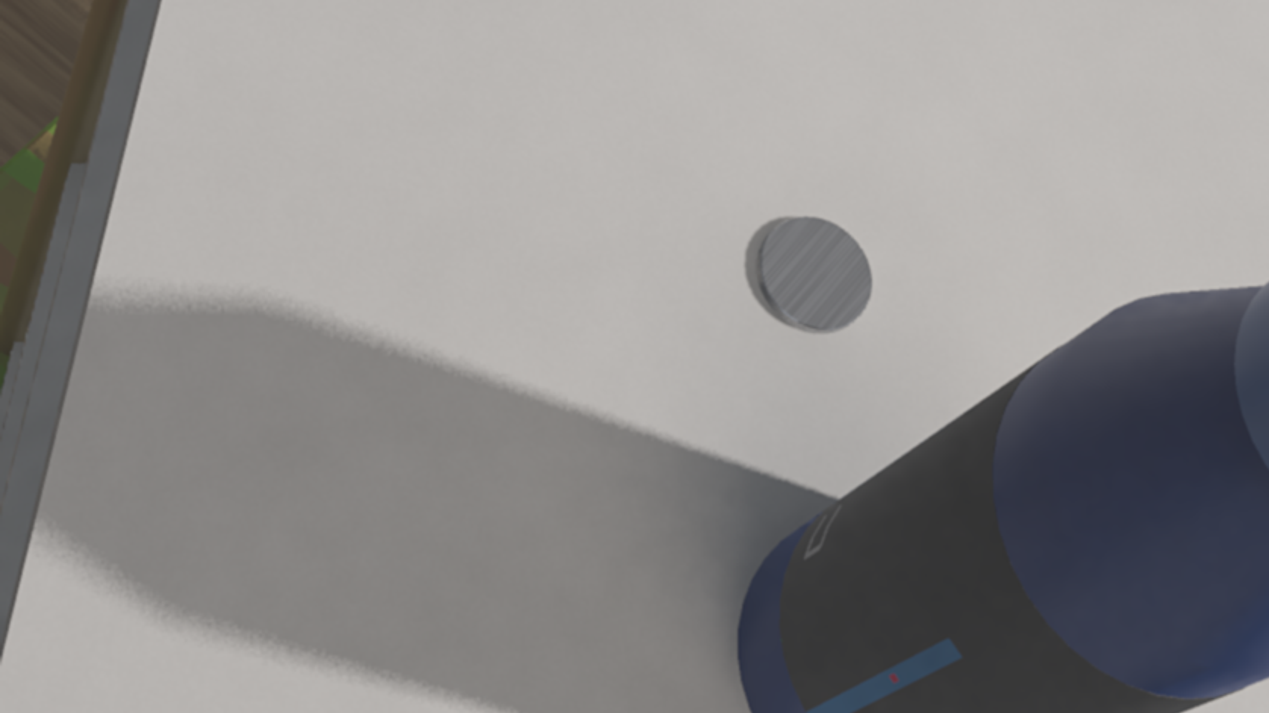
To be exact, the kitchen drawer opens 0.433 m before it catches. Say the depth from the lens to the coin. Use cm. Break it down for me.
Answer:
True size ≈ 1.8 cm
Edges: (771, 232), (856, 316)
Size in pixels = sqrt((856 - 771)^2 + (316 - 232)^2) = 120 px
Focal length ≈ 2260 px
Depth = focal length * true size / size in pixels = 2260 * 1.8 / 120 = 33.9 cm
